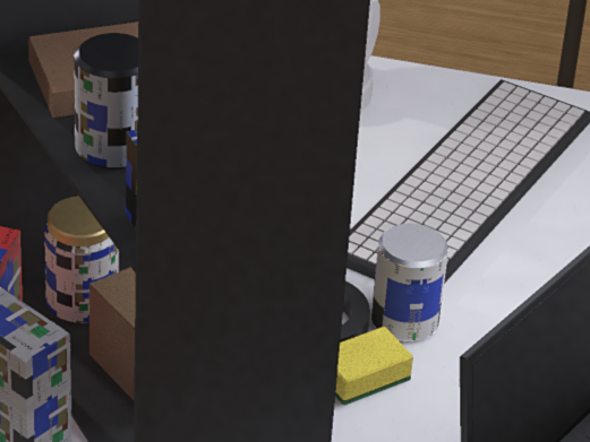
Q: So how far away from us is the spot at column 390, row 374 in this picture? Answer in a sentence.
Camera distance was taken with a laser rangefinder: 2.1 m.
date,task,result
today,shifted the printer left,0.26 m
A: The range from the camera to the spot at column 390, row 374 is 2.1 m.
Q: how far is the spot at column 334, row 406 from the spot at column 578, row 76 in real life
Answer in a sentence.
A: In the real scene, the spot at column 578, row 76 and the spot at column 334, row 406 are separated by 1.92 m, point to point.
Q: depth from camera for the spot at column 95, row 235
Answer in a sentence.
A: In camera coordinates, the spot at column 95, row 235 has a depth of 2.09 m.
